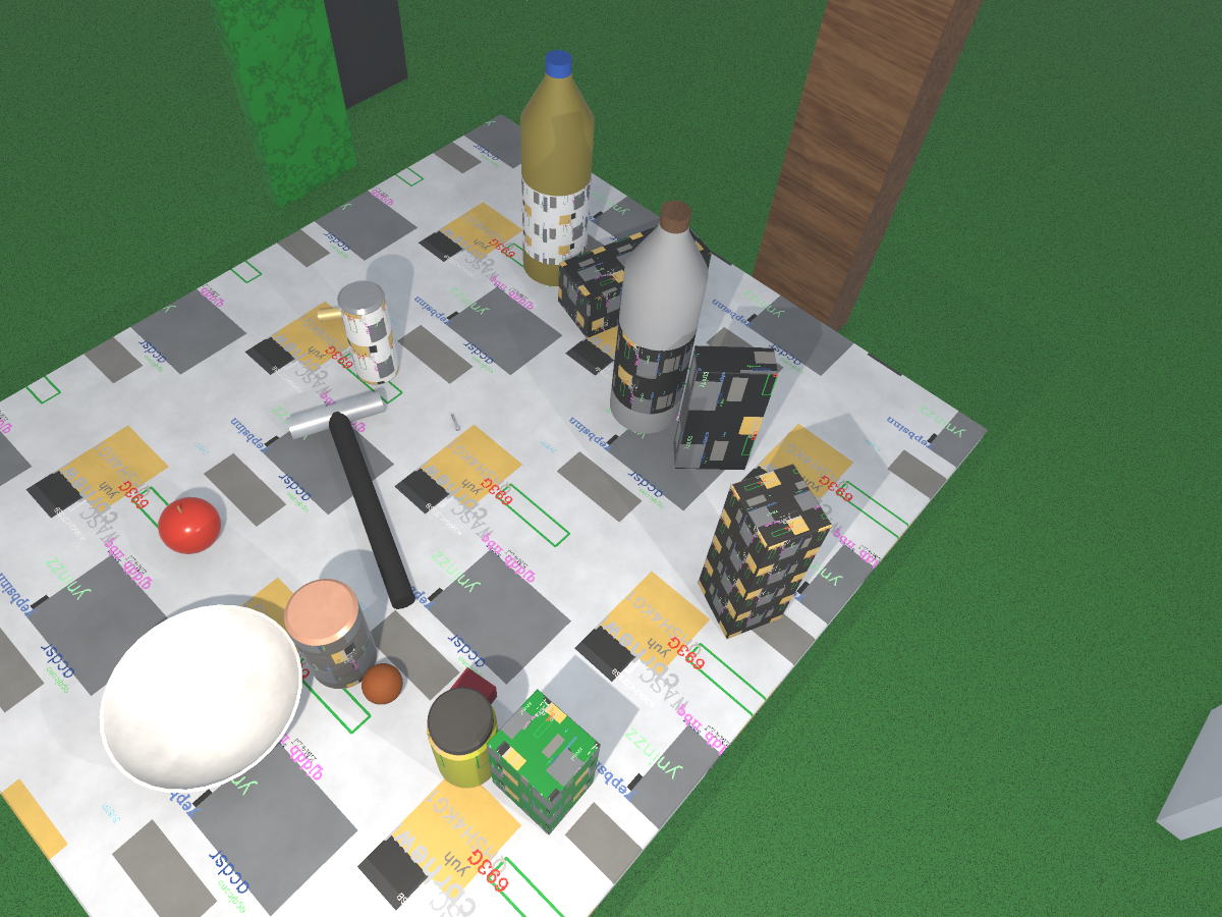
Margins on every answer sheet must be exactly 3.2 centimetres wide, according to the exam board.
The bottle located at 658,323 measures 8.2 centimetres across.
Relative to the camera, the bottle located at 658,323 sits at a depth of 93 centimetres.
